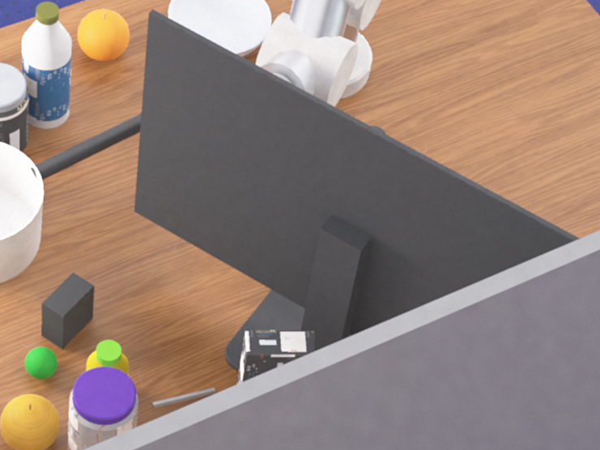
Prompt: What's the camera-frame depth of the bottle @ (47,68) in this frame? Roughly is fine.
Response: It's about 2.7 m away.

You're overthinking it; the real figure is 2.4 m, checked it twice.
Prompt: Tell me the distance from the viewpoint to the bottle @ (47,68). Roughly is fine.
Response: 2.4 m, going by the figure you gave.

